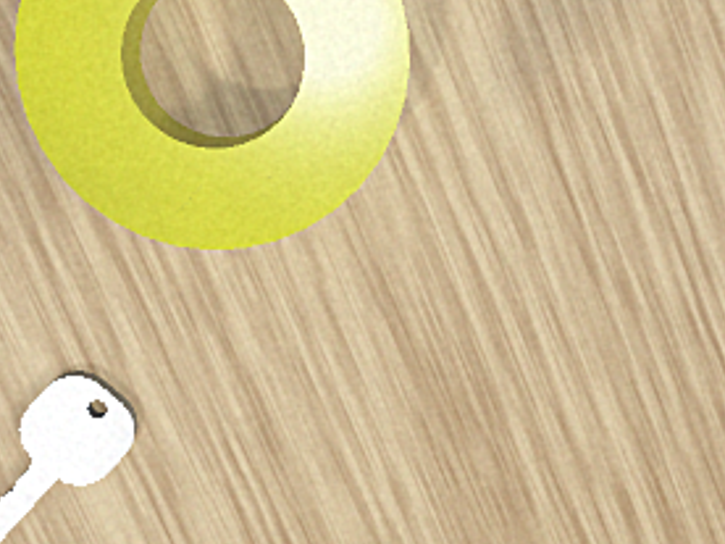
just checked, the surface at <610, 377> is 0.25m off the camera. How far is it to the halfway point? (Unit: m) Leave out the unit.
0.125

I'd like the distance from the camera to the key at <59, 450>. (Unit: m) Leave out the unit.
0.248

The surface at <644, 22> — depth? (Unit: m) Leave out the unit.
0.233

